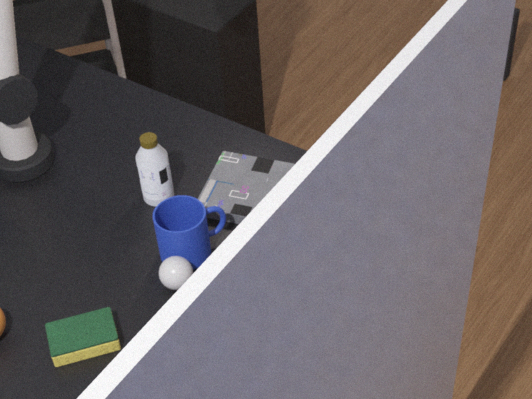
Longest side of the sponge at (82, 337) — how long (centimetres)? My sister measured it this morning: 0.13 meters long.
13 cm
